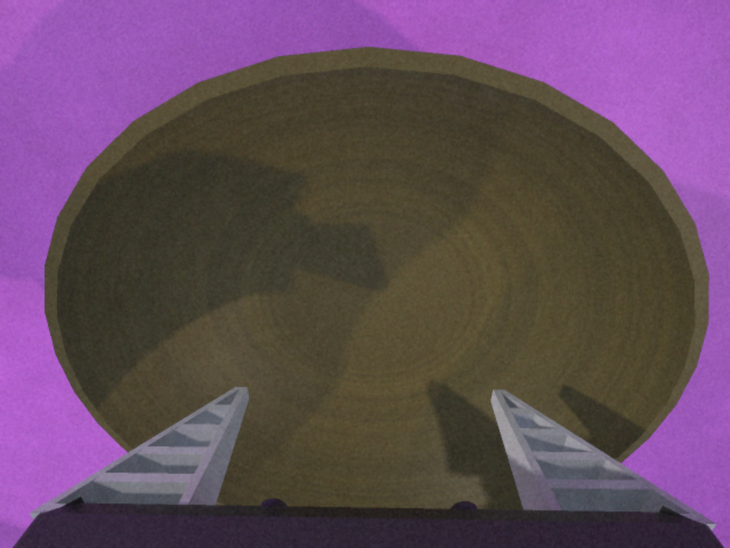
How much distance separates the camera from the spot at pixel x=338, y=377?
about 173mm

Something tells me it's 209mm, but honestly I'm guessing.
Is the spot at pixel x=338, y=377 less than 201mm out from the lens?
yes

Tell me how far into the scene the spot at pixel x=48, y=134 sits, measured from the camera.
about 122mm

